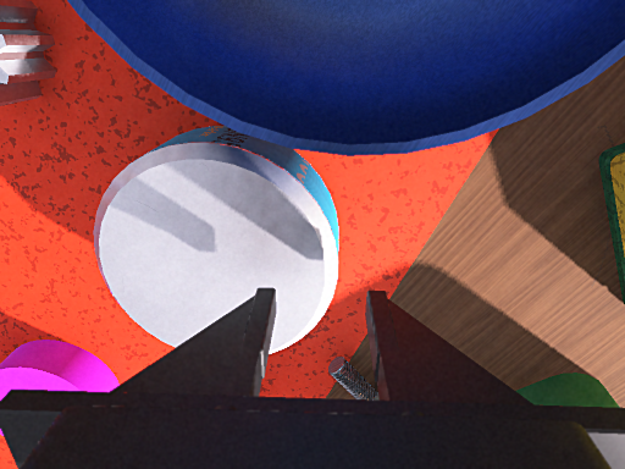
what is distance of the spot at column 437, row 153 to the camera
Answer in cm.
Its depth is about 15.1 cm.
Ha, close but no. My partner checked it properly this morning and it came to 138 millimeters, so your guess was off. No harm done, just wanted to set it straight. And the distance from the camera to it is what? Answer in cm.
13.8 cm.
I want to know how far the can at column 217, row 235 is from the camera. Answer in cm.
It's 12.1 cm away.
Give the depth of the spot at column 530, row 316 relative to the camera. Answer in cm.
Depth: 16.4 cm.
